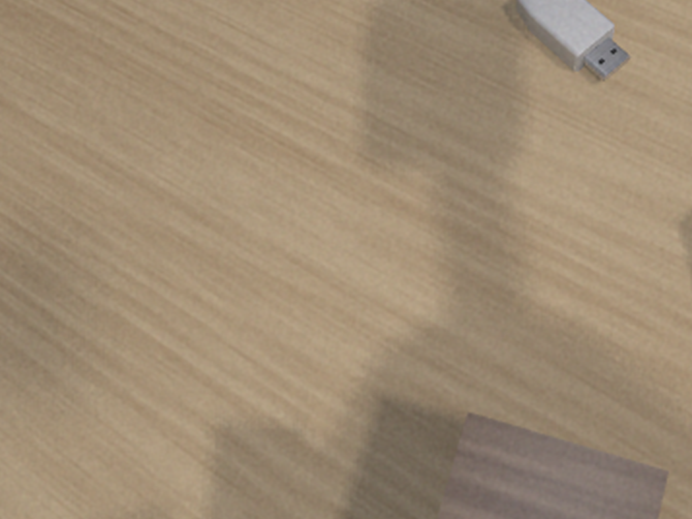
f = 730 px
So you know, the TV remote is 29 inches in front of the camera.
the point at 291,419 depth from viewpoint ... 6 inches
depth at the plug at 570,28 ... 6 inches
